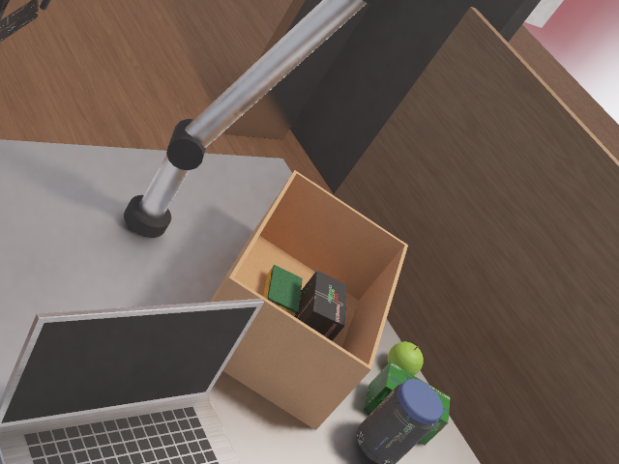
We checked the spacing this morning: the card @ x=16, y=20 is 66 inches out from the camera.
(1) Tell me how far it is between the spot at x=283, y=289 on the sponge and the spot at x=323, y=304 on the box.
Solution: 4.8 inches
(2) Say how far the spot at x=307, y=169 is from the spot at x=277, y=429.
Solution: 100.5 inches
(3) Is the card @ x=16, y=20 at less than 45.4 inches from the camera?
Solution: no
